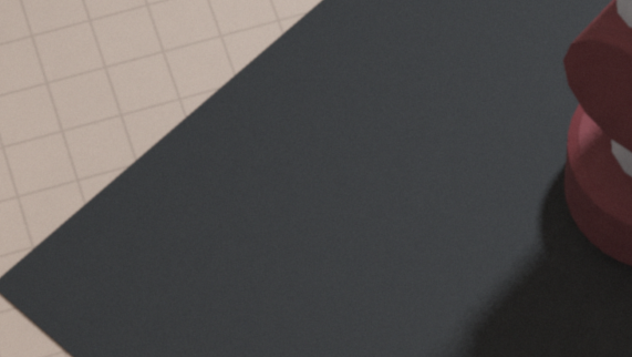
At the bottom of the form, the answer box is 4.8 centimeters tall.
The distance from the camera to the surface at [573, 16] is 114 centimeters.
